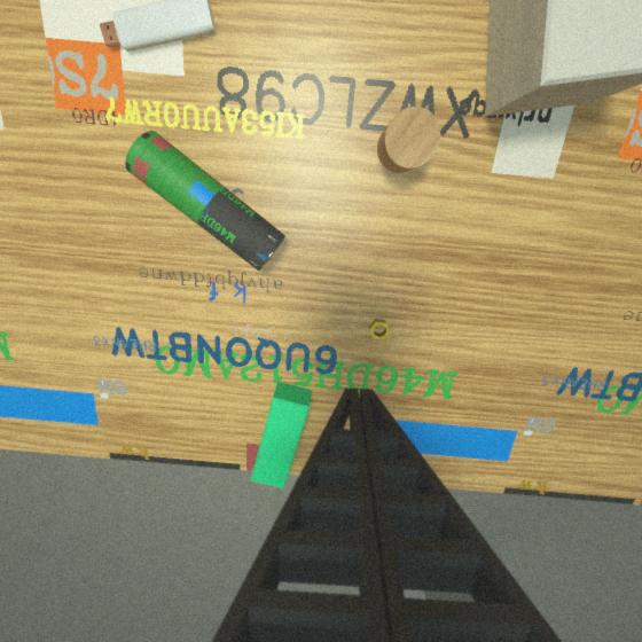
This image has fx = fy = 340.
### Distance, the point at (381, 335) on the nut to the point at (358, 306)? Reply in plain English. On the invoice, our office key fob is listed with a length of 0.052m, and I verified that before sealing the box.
Just about 0.02m.

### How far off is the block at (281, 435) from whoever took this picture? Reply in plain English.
Somewhere near 0.186m.

